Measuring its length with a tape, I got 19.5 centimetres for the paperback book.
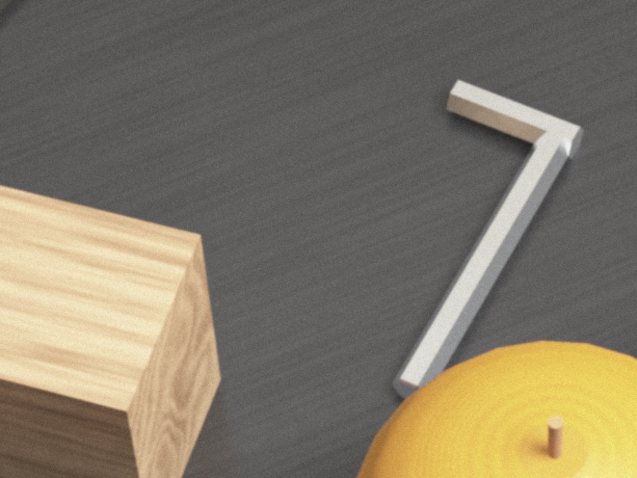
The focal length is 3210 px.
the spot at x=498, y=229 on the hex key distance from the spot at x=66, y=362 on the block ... 10.8 centimetres
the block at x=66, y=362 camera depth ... 58.2 centimetres
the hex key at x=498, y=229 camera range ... 64.8 centimetres
